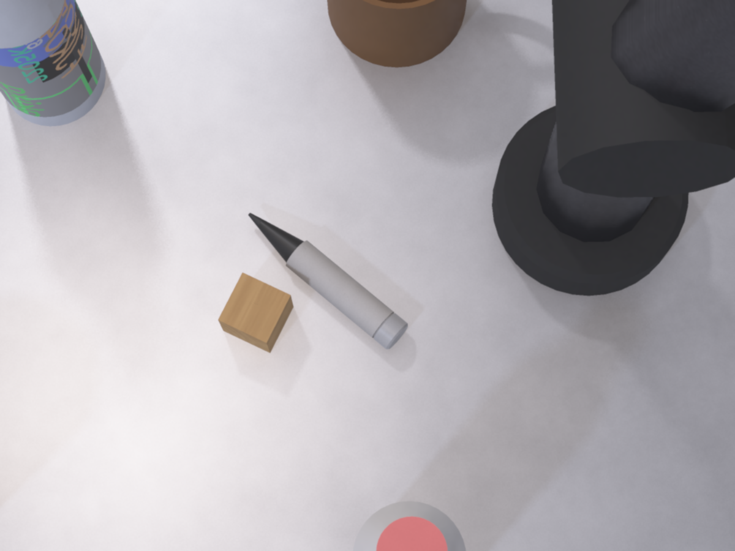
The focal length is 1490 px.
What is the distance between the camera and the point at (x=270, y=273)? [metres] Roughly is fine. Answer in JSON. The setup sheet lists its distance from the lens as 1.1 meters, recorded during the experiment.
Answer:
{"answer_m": 1.1}
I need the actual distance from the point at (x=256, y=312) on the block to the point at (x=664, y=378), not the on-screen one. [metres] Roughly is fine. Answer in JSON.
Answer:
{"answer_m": 0.3}
